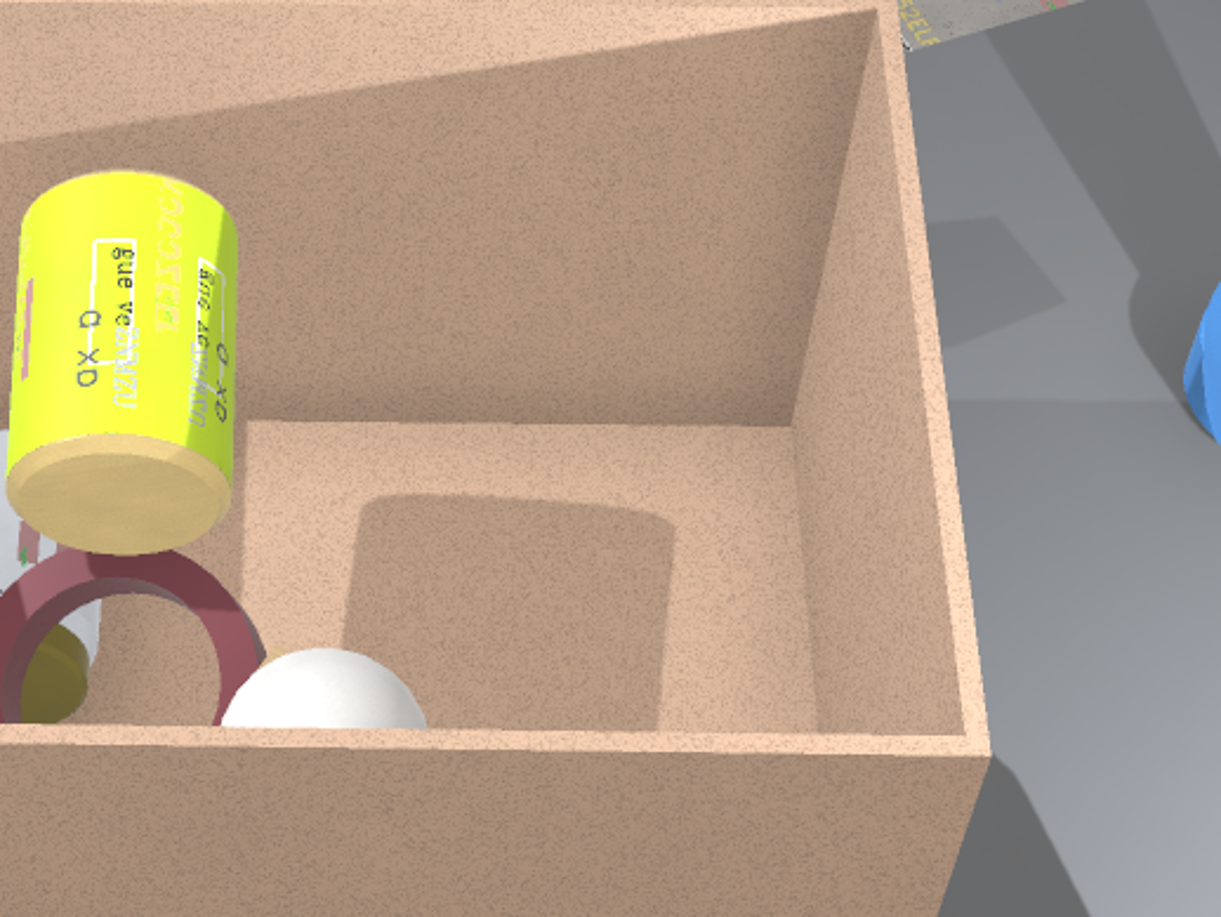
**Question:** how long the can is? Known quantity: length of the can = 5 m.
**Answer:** About 5 inches, going by the photo. Is 5 m a typo?

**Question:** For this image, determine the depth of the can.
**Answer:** 39 inches

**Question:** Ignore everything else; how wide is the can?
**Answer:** 2.8 inches

